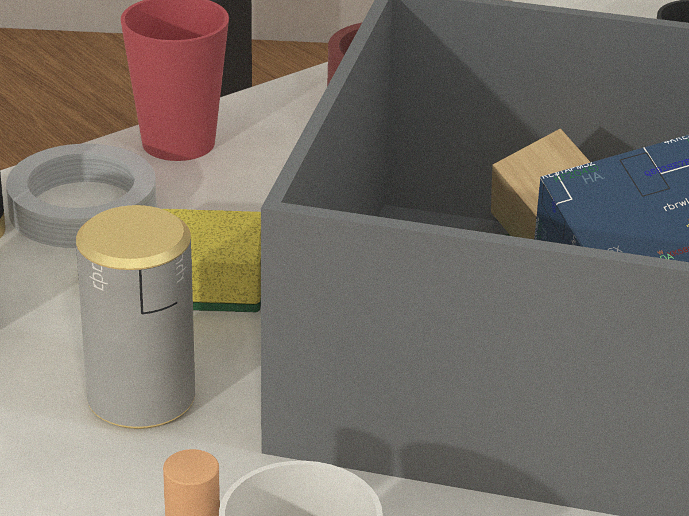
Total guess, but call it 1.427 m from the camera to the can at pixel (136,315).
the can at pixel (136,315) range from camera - 1.025 m
